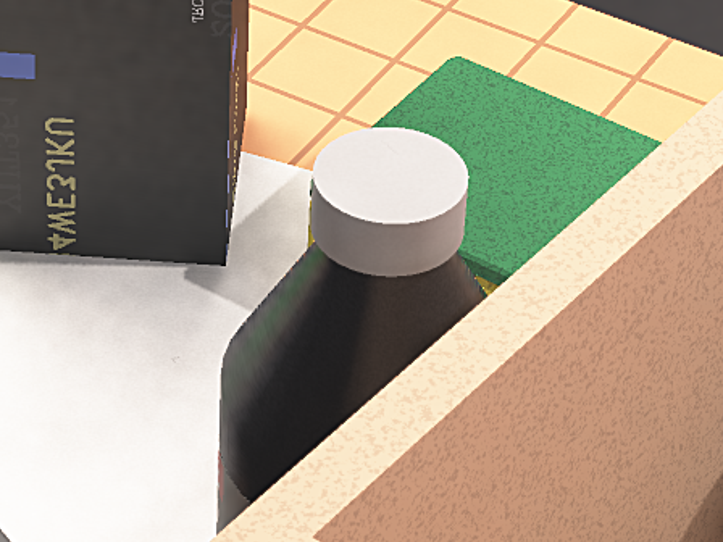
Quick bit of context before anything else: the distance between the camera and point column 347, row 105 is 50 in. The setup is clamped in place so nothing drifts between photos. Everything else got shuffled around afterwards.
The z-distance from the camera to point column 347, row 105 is 50 in.
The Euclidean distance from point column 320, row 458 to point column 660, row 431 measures 6.8 in.
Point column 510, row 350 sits 31.8 in from the camera.
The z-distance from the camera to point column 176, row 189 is 45.9 in.
